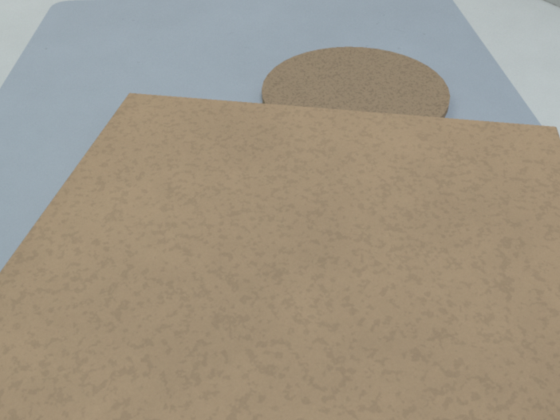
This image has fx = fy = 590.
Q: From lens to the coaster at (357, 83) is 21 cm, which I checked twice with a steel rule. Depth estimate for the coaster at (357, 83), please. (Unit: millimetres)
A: The depth is 210 mm.
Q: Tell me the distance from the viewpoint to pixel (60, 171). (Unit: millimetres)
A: It's 178 mm away.
